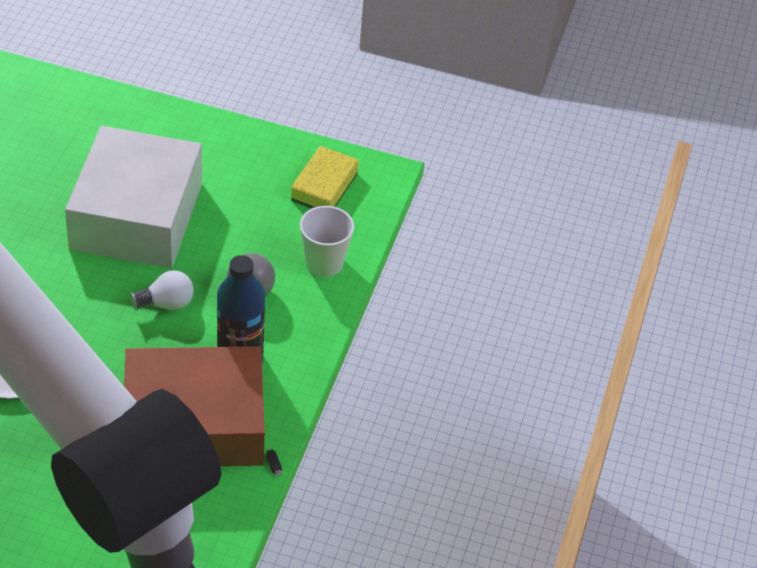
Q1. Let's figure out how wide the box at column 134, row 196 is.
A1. Somewhere near 0.17 metres.

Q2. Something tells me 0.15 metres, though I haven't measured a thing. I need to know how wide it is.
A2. Around 0.17 metres, I'd say.

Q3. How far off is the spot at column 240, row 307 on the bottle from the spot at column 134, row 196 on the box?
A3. roughly 0.3 metres

